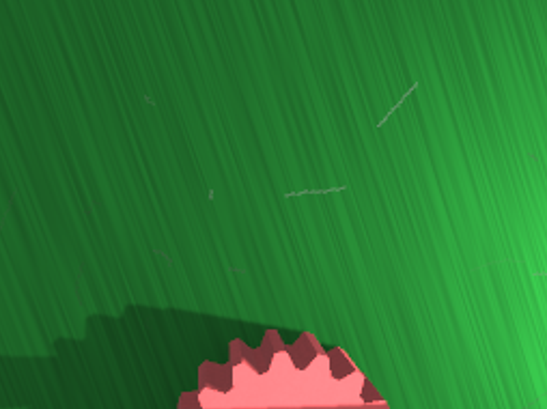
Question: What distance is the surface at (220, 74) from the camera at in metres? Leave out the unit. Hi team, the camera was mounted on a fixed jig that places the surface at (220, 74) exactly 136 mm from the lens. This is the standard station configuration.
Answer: 0.136

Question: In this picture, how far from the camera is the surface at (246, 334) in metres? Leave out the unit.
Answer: 0.139

